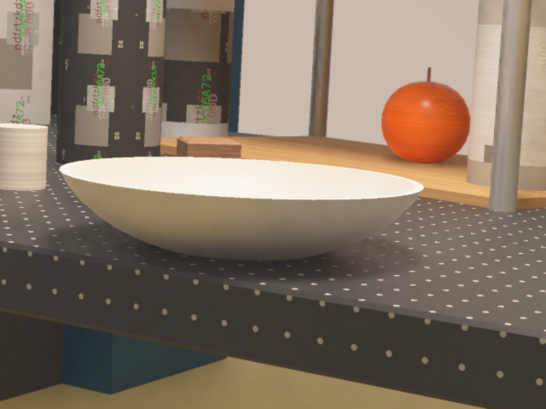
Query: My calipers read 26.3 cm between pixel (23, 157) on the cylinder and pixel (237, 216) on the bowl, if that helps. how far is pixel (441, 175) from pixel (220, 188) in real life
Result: around 28.3 cm
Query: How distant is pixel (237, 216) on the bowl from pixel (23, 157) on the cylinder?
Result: 26.3 cm
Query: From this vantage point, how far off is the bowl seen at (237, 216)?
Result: around 52.1 cm
